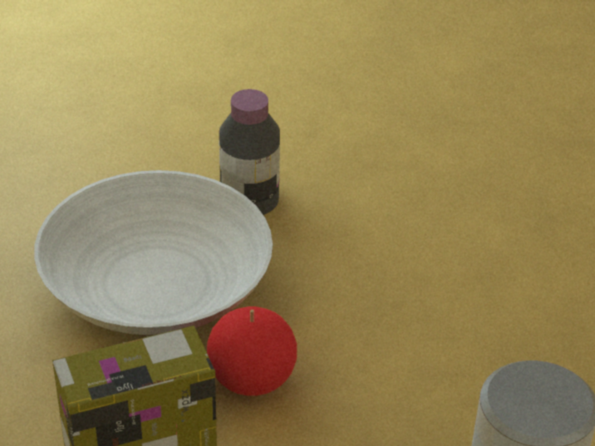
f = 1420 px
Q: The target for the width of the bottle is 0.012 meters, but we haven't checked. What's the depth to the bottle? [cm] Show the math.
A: True span ~ 4.8 cm
Opposite edges: (219, 151), (279, 151)
Span in the image = 279 - 219 = 60 px
Depth = focal length * true span / span in the image = 1420 * 4.8 / 60 = 113.6 cm
